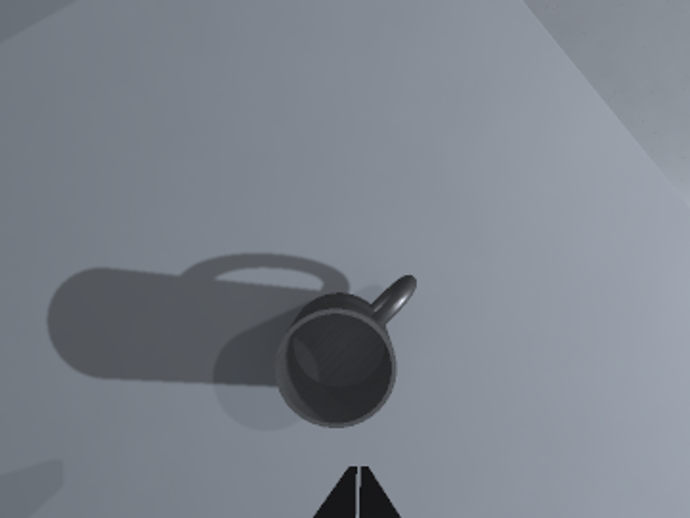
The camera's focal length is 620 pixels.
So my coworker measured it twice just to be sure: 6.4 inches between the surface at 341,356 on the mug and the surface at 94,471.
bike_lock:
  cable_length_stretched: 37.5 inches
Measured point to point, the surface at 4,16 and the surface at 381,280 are 9.8 inches apart.
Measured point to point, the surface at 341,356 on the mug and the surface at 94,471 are 6.4 inches apart.
